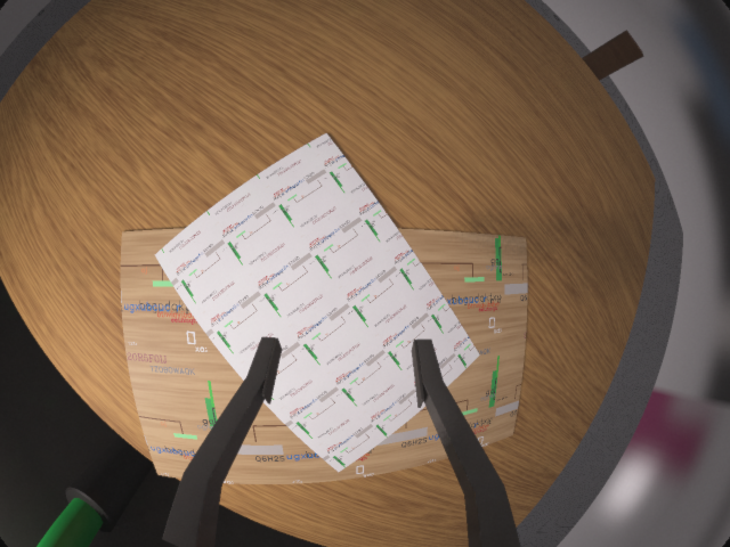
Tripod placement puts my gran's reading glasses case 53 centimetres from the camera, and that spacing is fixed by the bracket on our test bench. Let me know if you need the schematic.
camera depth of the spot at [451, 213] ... 29.4 centimetres
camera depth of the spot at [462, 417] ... 9.9 centimetres
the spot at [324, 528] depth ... 25.1 centimetres
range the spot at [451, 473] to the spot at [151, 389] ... 37.3 centimetres
